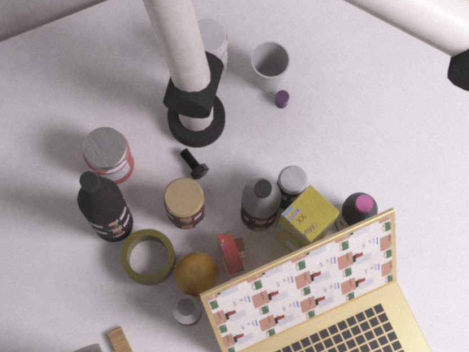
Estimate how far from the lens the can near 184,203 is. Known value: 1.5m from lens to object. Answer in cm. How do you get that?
Depth = 150.0 cm (as stated)
So the depth is 150.0 cm.
